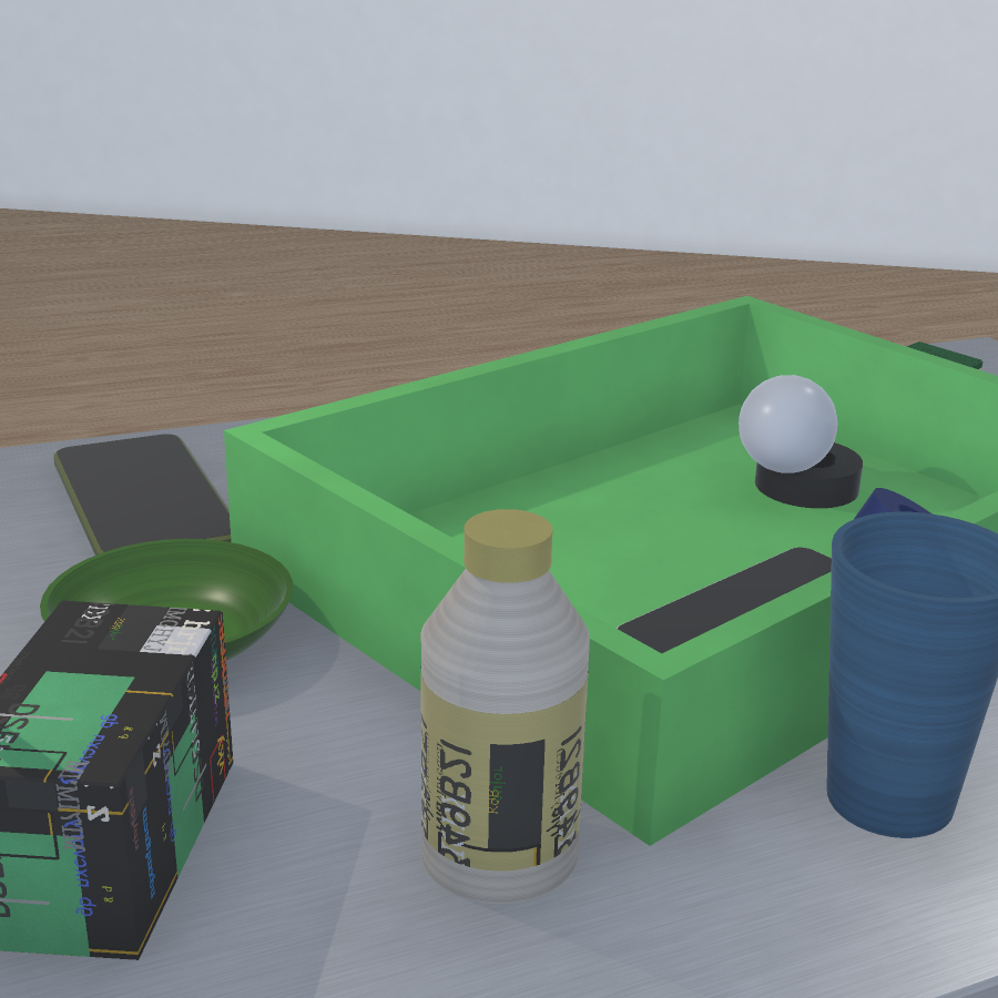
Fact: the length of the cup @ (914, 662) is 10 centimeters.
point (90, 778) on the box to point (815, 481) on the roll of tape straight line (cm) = 38
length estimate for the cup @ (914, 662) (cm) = 10
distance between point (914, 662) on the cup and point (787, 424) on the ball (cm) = 23
